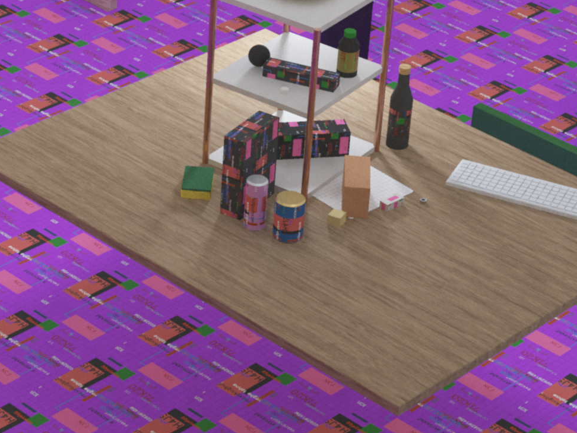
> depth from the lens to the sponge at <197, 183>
5.13 meters.
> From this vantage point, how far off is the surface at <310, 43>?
5.35 meters.
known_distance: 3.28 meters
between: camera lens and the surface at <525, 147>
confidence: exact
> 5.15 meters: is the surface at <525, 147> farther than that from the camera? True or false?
False.
